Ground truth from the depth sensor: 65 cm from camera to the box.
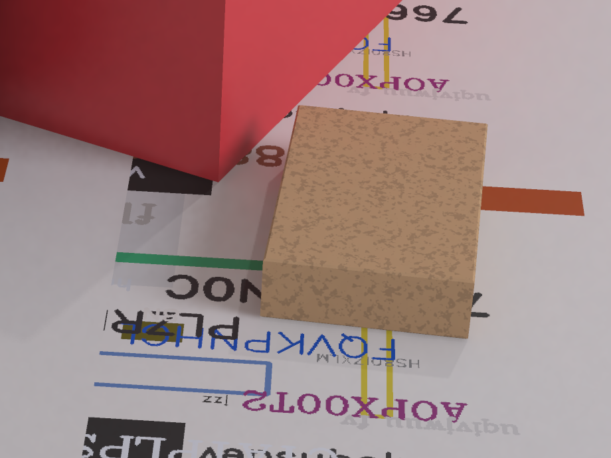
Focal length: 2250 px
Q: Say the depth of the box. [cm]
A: 65 cm
